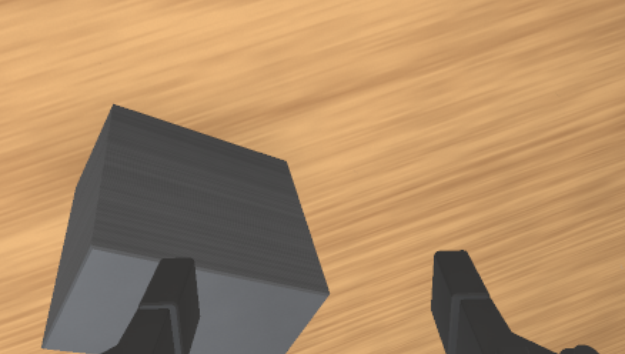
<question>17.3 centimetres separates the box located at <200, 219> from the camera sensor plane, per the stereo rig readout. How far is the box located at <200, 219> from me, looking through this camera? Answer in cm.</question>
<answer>17.3 centimetres.</answer>
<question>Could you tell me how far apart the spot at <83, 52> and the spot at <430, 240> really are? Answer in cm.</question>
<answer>Around 19.7 centimetres.</answer>
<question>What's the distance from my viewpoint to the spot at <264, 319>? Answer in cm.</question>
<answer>Around 17.6 centimetres.</answer>
